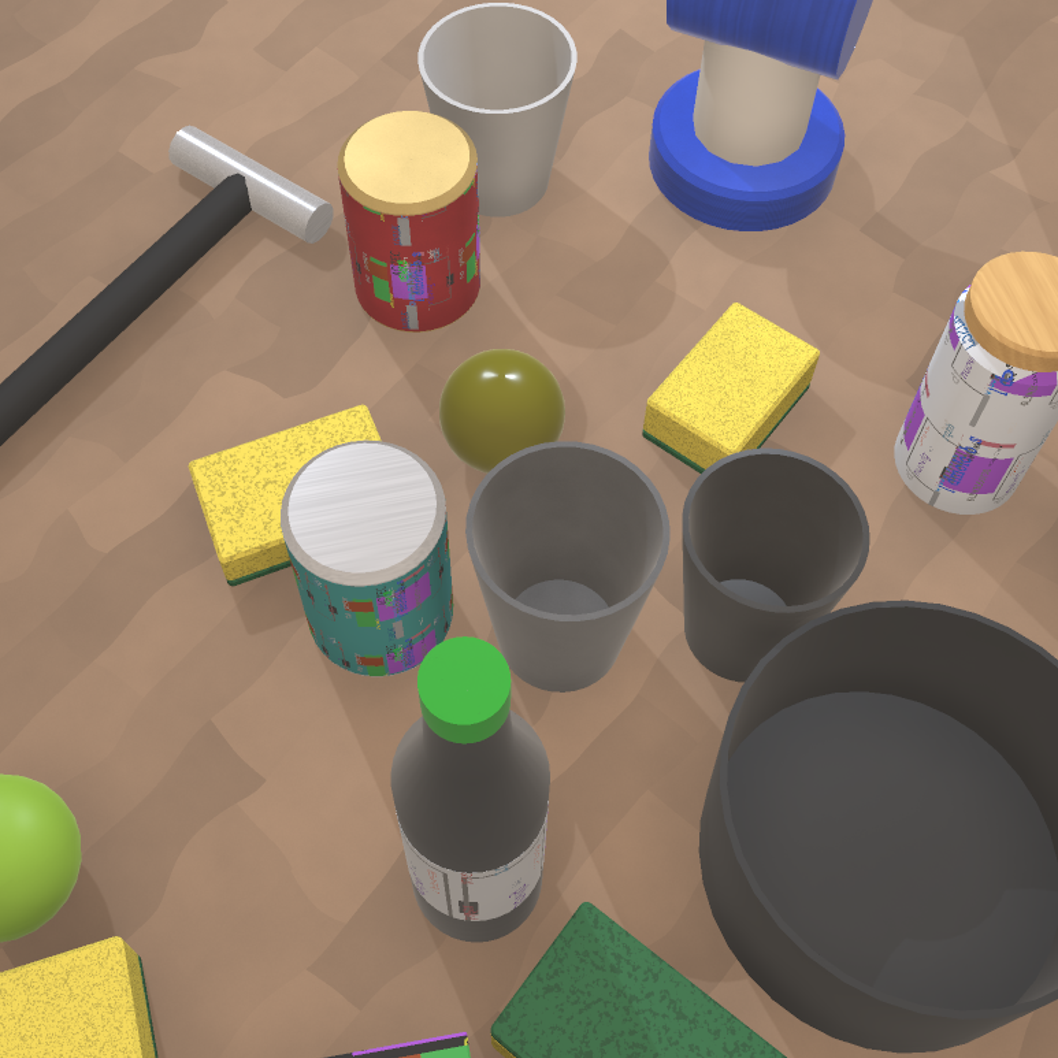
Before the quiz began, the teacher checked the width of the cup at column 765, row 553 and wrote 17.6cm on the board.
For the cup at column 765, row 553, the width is 17.6cm.
